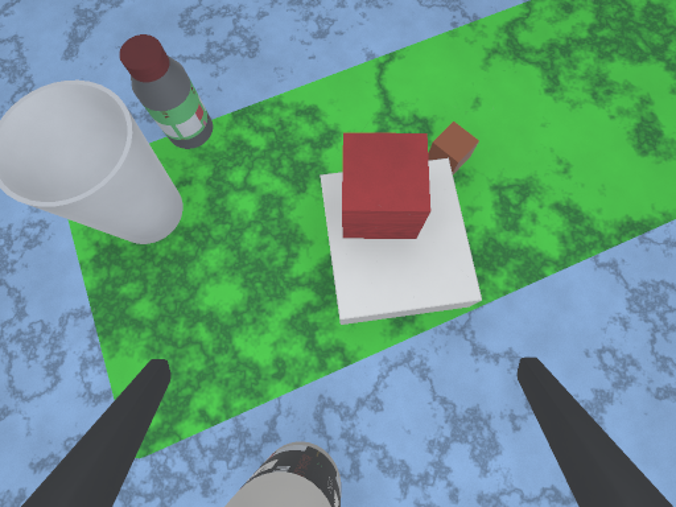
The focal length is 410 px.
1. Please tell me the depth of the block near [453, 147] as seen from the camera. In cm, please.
It's 33 centimeters away.
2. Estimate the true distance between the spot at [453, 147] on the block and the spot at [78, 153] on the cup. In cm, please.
I get 29 centimeters.
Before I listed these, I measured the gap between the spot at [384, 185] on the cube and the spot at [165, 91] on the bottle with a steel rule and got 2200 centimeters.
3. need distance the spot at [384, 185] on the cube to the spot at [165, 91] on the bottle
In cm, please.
About 18 centimeters, going by the photo. Is 2200 centimeters a typo?
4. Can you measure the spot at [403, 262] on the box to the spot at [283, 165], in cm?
That's roughly 14 centimeters.
